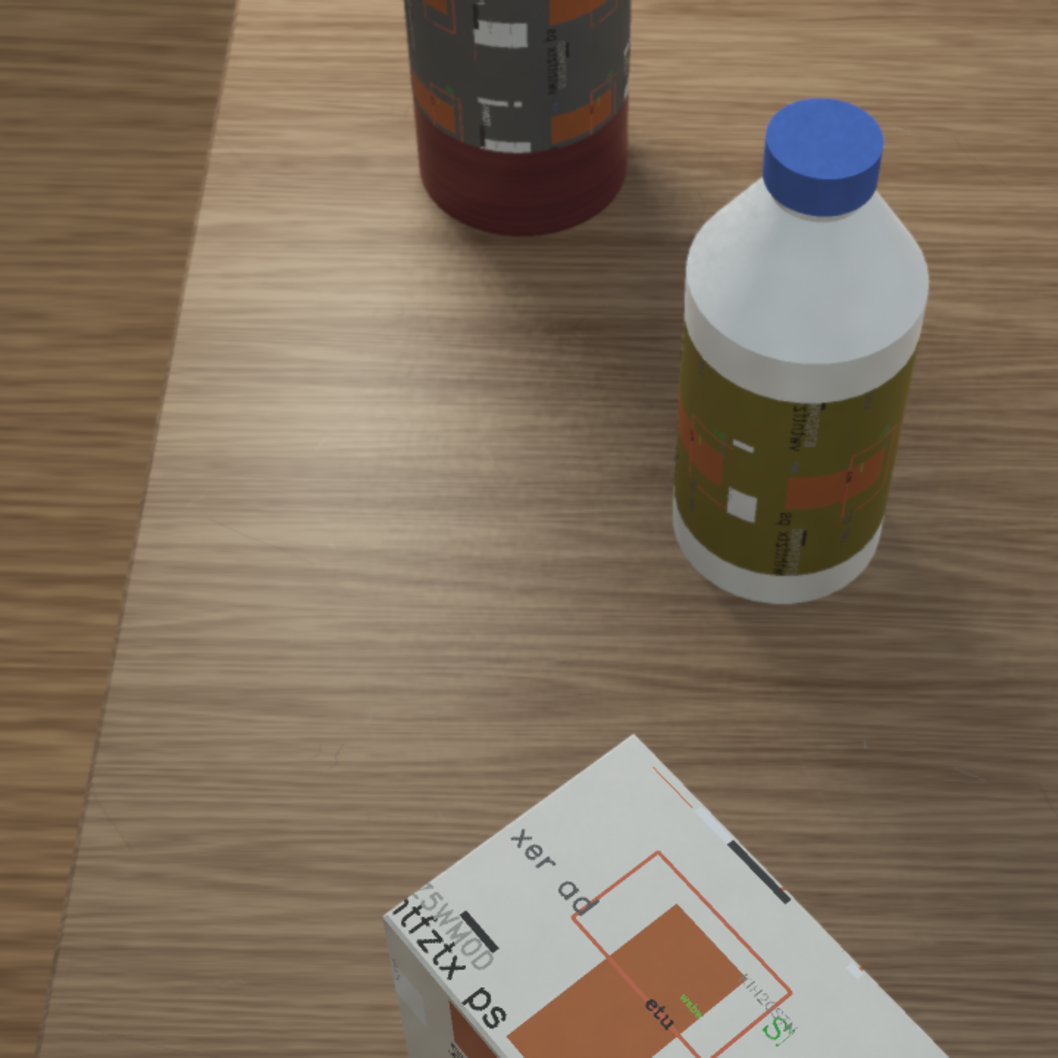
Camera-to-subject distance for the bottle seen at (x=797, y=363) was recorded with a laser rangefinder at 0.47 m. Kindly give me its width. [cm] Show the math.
Distance from the camera ≈ 47.0 cm, as given
Edges: (683, 329), (912, 371)
Apparent span = √((912 − 683)² + (371 − 329)²) = 233 px
Focal length ≈ 1990 px
Actual span = distance from the camera × apparent span / focal length = 47.0 × 233 / 1990 = 5.5 cm
